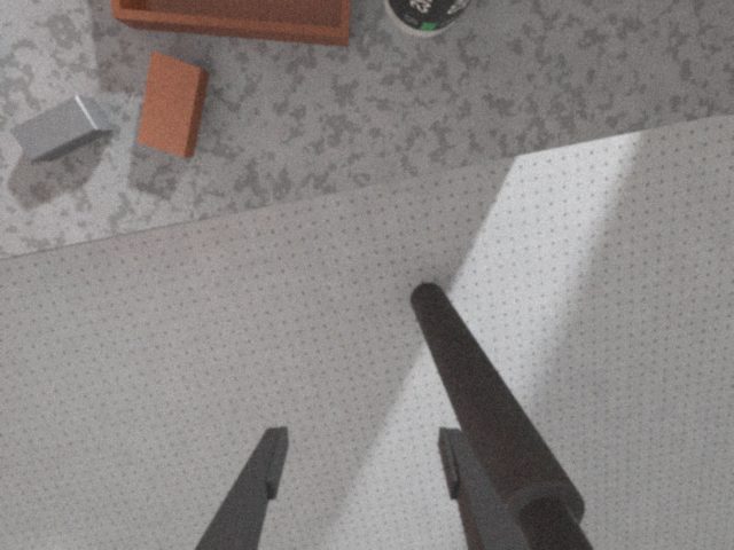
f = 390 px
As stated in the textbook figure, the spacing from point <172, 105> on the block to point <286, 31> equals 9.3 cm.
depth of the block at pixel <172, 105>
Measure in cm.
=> Roughly 26.9 cm.
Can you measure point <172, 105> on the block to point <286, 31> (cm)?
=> 9.3 cm.
